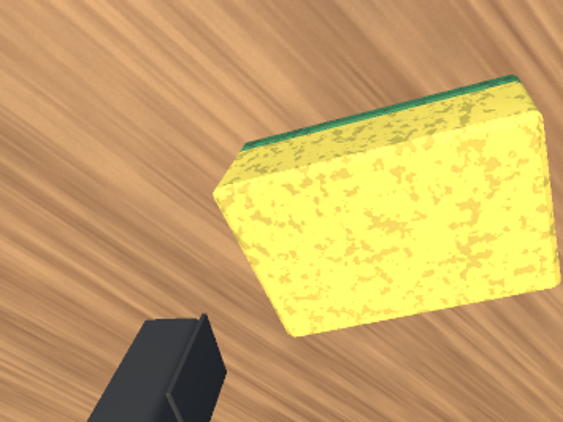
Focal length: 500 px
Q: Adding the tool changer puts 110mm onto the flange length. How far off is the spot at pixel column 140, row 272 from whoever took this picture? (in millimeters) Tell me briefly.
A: Somewhere near 209mm.
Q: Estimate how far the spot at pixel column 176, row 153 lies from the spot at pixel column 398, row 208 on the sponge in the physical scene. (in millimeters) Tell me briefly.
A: roughly 80mm
